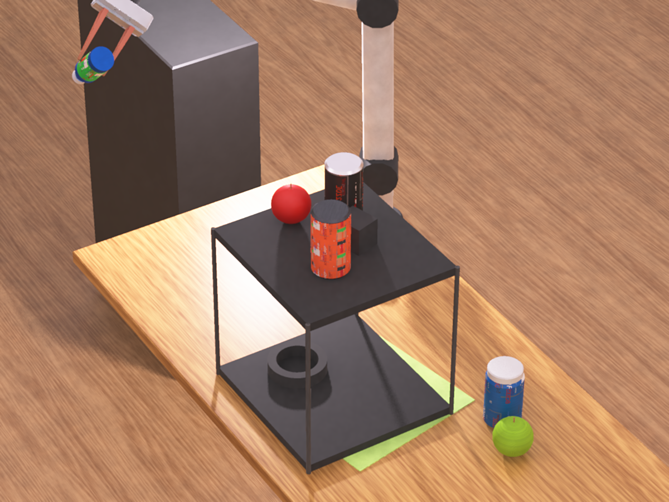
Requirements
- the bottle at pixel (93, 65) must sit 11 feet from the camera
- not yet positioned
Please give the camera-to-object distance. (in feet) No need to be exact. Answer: 14
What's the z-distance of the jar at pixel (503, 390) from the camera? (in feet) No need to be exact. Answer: 13
